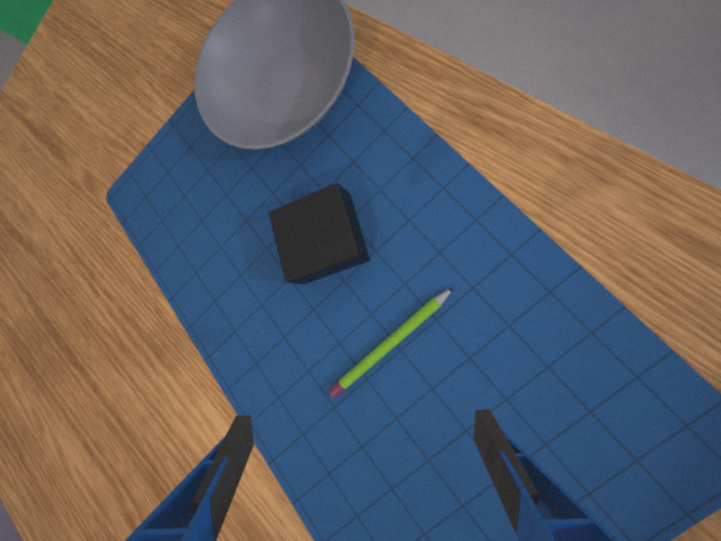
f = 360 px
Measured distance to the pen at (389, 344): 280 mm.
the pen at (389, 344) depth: 280 mm
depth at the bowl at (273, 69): 349 mm
